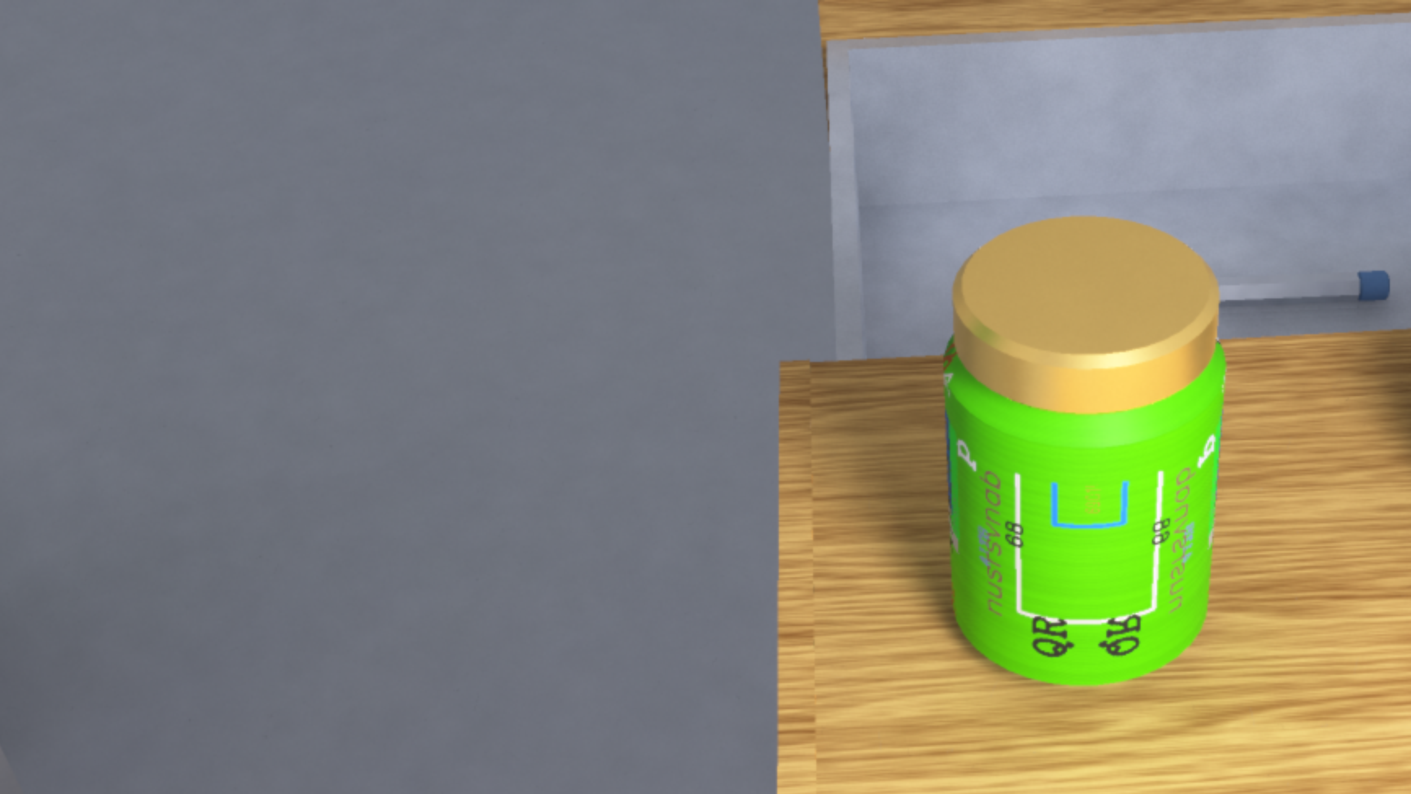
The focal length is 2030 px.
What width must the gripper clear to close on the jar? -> ~5.8 cm.
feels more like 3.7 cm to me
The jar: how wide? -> ~5.8 cm.
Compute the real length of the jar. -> ~10.4 cm.
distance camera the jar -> ~41.6 cm.
